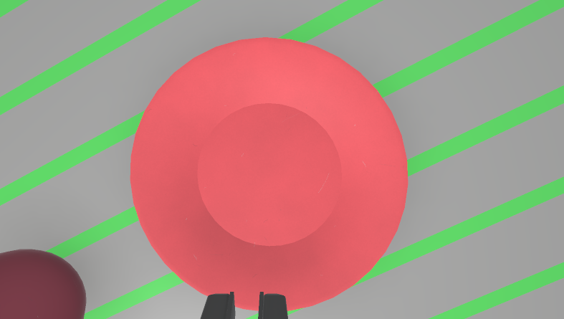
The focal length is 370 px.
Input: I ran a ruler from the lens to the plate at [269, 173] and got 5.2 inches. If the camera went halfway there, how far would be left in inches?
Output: 2.6
